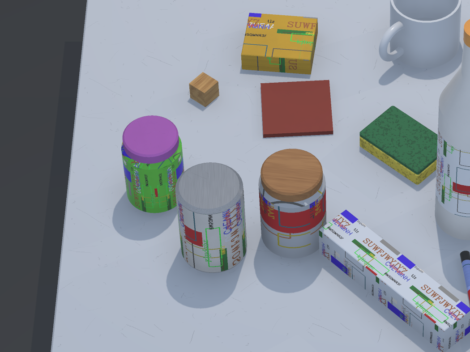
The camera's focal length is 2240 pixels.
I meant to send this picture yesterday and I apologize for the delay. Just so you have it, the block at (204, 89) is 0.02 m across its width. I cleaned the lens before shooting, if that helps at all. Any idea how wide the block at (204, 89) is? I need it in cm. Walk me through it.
Real size = 2.0 cm (given)
No estimate is needed, so the answer is 2.0 cm.
